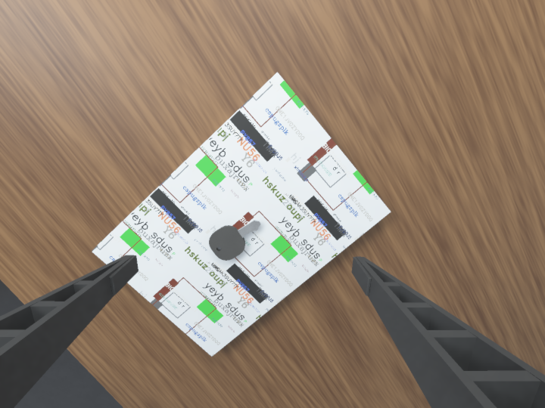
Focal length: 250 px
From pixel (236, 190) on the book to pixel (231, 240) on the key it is 43 millimetres.
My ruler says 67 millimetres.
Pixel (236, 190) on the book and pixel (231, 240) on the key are 67 millimetres apart.
